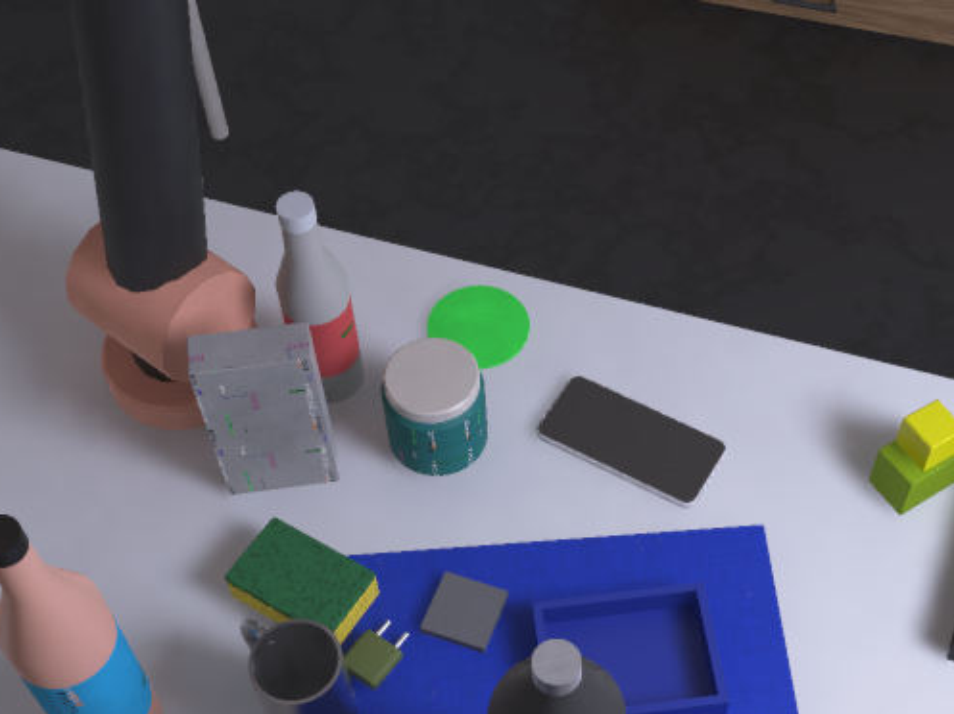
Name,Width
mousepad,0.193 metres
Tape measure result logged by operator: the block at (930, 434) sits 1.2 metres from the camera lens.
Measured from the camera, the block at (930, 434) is 1.2 metres away.
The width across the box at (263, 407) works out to 0.095 metres.
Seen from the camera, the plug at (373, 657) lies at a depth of 1.172 metres.
